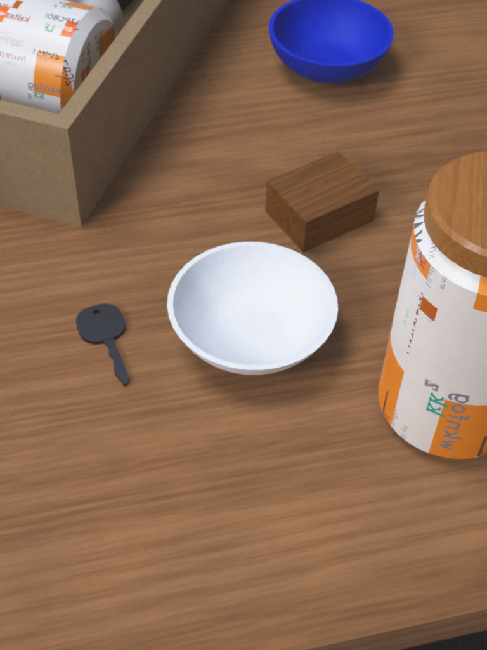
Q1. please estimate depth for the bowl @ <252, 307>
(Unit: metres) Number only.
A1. 0.559

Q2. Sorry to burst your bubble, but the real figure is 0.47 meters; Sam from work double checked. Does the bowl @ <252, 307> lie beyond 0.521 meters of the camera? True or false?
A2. false

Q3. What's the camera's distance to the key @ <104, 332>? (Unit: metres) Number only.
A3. 0.459

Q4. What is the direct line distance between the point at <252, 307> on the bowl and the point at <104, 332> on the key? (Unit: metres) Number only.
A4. 0.071

